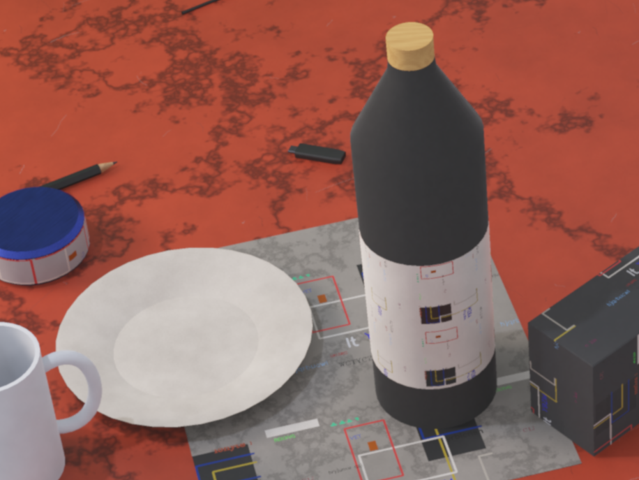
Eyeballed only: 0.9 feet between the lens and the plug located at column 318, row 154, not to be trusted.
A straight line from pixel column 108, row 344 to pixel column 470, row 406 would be 0.9 feet long.
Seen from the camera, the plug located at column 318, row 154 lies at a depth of 6.1 feet.
